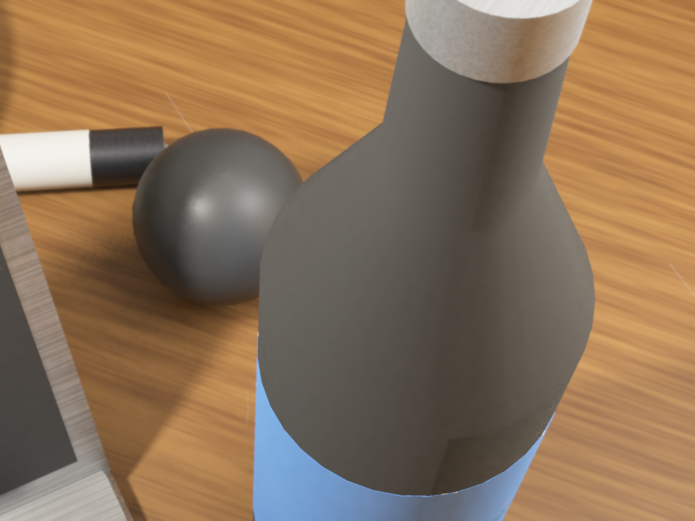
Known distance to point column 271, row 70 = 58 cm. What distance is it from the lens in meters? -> 0.58m from the camera.
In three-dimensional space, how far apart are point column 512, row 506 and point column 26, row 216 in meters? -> Straight line: 0.204m.
